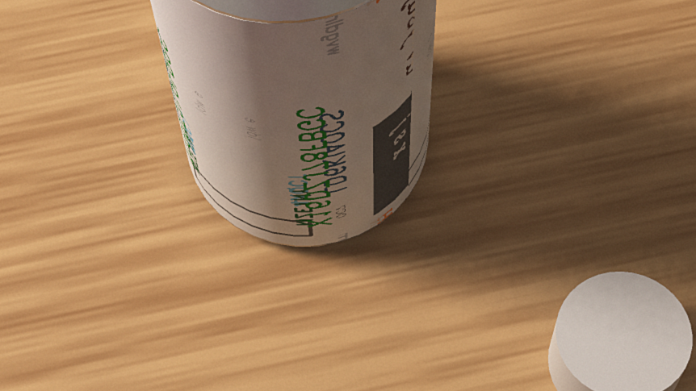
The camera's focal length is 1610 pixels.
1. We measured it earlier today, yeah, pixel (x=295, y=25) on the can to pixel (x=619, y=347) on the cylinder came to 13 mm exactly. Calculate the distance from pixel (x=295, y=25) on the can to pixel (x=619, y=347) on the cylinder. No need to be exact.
Roughly 13 centimetres. The 13 mm figure must have the wrong number or unit.
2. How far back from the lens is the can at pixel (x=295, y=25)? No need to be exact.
33 centimetres
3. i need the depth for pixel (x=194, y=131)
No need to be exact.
39 centimetres
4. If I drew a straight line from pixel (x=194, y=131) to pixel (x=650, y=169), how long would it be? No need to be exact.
13 centimetres
